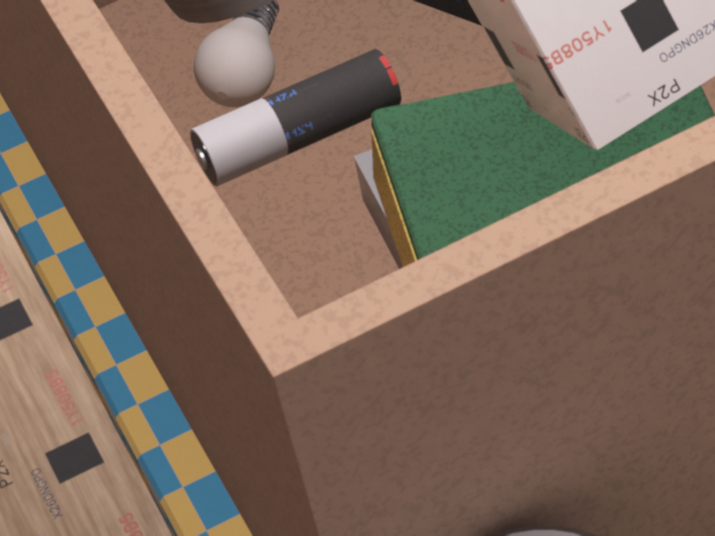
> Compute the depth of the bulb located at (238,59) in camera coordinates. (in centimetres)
around 85.6 cm
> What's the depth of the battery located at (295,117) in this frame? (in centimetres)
around 70 cm
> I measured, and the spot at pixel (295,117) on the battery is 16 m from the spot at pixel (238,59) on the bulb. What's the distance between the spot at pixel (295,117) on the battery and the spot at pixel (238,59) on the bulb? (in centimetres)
It looks closer to 16.2 cm, so I'd double-check that 16 m.
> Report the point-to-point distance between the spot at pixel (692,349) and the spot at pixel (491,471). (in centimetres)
around 6.7 cm
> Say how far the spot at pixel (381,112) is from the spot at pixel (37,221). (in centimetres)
around 20.8 cm
